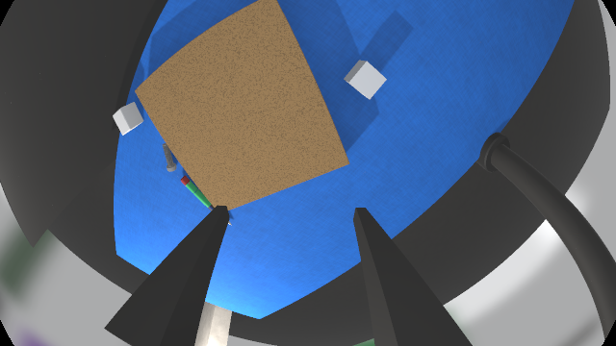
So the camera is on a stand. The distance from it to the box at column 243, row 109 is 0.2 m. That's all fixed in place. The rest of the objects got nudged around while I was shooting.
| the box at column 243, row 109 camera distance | 0.2 m. |
